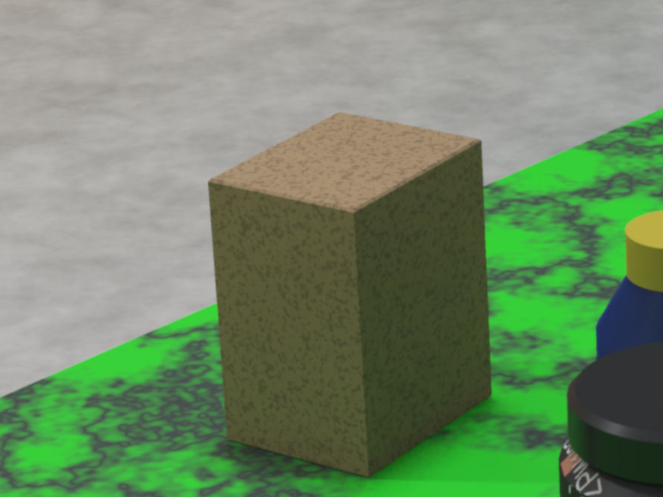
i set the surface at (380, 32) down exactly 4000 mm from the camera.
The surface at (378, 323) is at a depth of 1166 mm.
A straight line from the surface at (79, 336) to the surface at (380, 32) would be 926 mm long.
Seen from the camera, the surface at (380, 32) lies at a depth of 4000 mm.
